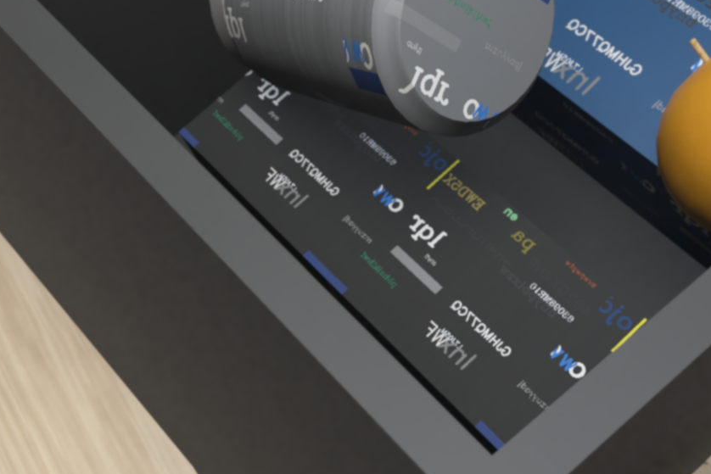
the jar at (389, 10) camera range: 11.6 inches
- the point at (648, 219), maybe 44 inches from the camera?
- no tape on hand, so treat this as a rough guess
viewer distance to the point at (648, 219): 19.1 inches
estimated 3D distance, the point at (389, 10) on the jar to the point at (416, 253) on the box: 4.4 inches
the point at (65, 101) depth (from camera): 9.6 inches
